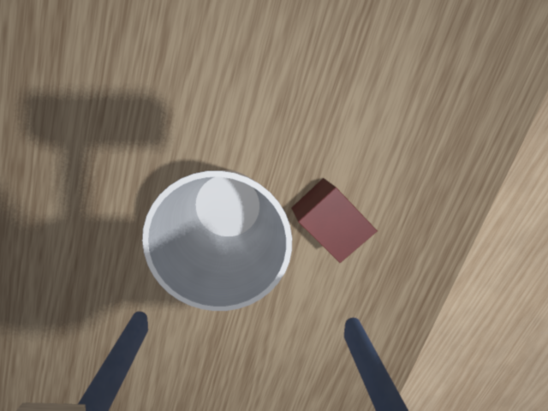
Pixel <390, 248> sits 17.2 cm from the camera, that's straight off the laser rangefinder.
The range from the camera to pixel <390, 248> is 17.2 cm.
